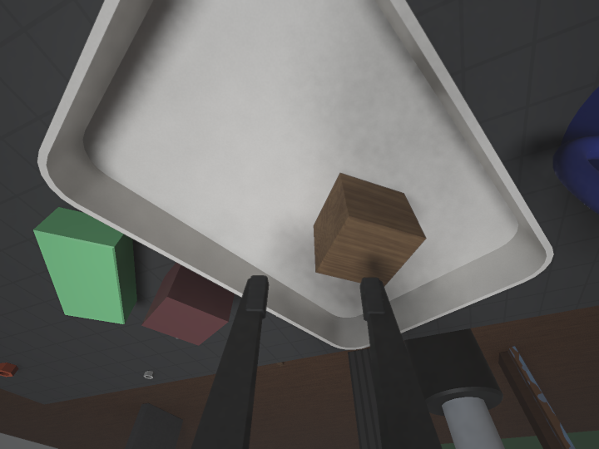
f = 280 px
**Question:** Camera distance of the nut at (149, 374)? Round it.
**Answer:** ~32 centimeters

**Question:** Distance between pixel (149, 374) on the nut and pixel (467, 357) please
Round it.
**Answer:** ~37 centimeters

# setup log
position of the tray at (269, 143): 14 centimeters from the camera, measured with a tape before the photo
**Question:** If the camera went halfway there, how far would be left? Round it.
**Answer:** 7 centimeters

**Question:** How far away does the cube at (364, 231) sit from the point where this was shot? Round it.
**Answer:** ~12 centimeters

